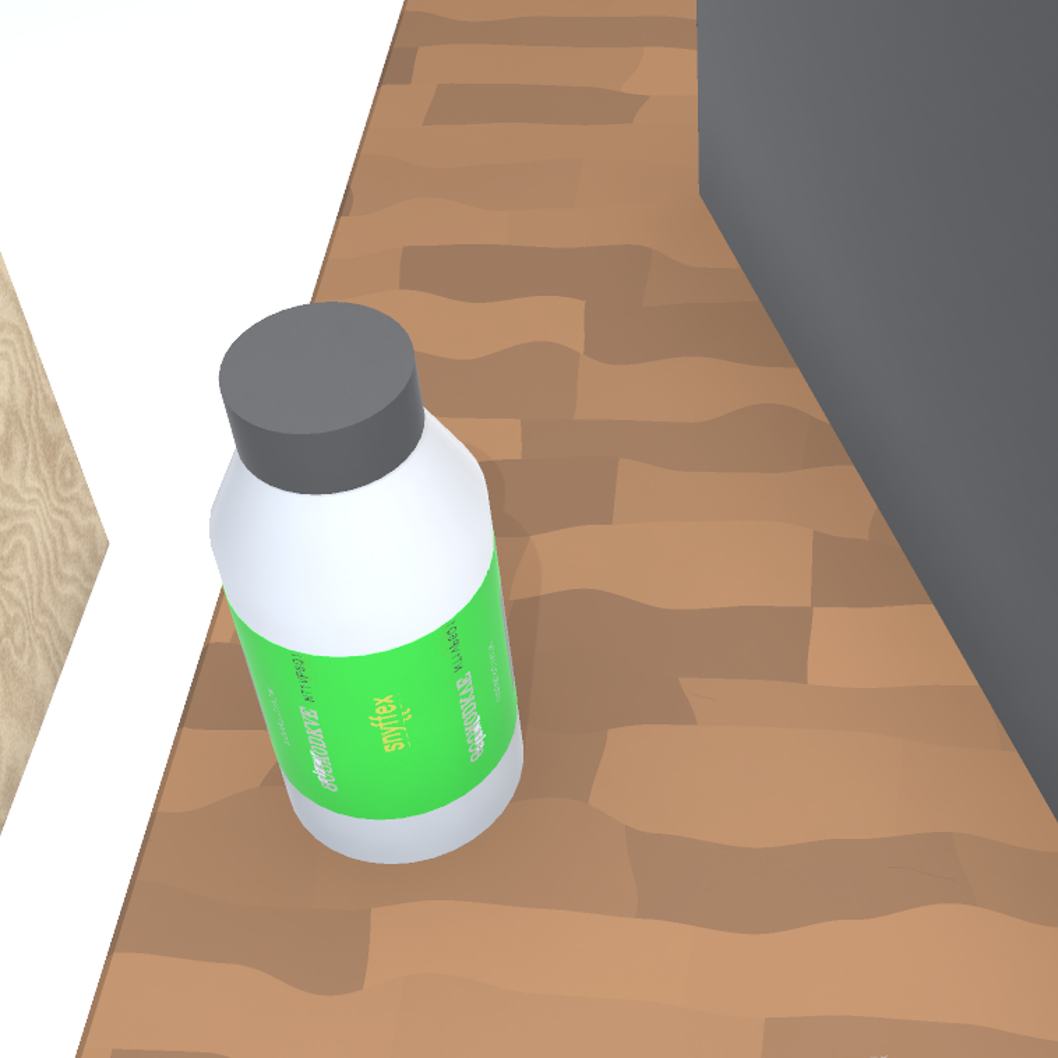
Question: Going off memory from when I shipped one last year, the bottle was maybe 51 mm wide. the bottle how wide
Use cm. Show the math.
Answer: Distance ≈ 29.8 cm
Edges: (233, 620), (495, 543)
Span in the image = √((495 − 233)² + (620 − 543)²) = 273 px
Focal length ≈ 1800 px
True span = distance × span in the image ÷ focal length = 29.8 × 273 ÷ 1800 = 4.5 cm
